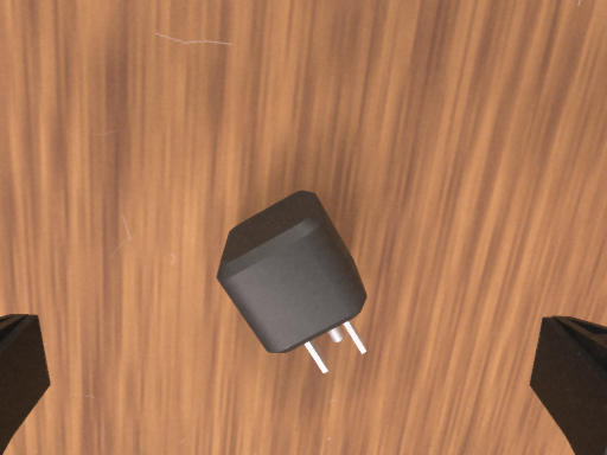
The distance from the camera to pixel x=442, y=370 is 180 mm.
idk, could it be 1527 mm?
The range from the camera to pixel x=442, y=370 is 180 mm.
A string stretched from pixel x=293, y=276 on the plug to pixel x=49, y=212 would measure 84 mm.
